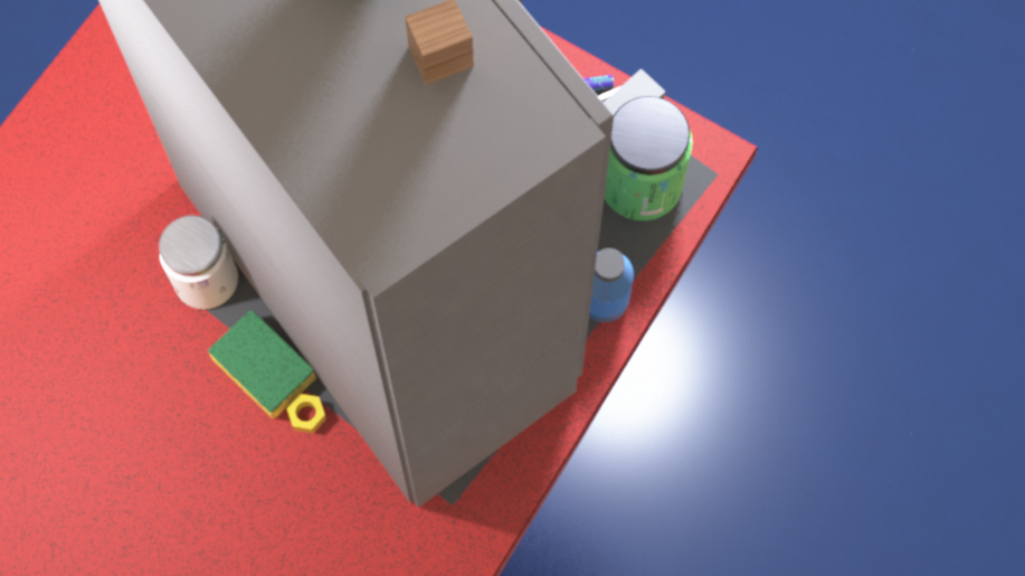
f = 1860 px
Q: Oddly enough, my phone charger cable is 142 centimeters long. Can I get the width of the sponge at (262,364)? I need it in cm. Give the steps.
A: Depth ~ 181.1 cm
Edge pixels: (239, 386), (284, 341)
Size in the image = sqrt((284 - 239)**2 + (386 - 341)**2) = 64 px
Physical size = depth * size in the image / focal length = 181.1 * 64 / 1860 = 6.2 cm
